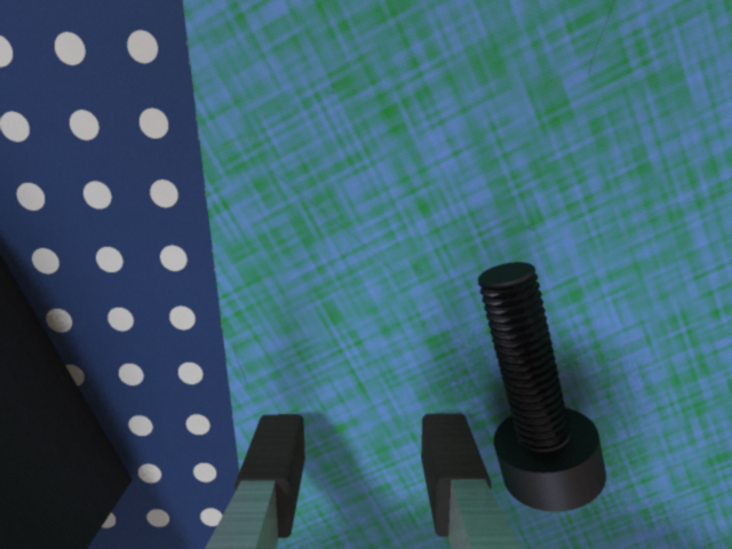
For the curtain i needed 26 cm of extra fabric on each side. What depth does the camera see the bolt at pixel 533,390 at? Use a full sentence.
The z-distance from the camera to the bolt at pixel 533,390 is 10 cm.

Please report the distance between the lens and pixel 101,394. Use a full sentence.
The range from the camera to pixel 101,394 is 11.9 cm.

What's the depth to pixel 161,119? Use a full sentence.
The scene depth at pixel 161,119 is 10 cm.

